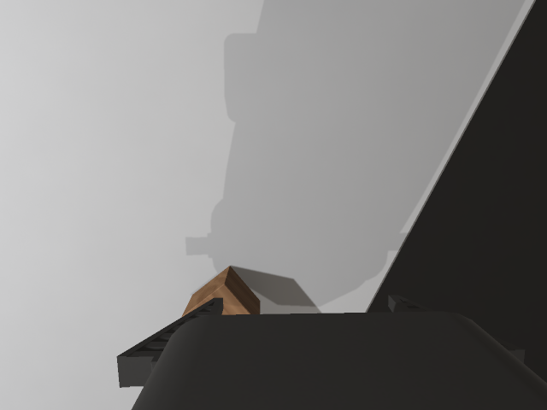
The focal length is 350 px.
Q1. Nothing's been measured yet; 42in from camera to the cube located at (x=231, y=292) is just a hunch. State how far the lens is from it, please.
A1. 7.5in

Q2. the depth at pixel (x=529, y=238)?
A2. 47.5in

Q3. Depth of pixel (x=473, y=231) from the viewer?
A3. 47.2in

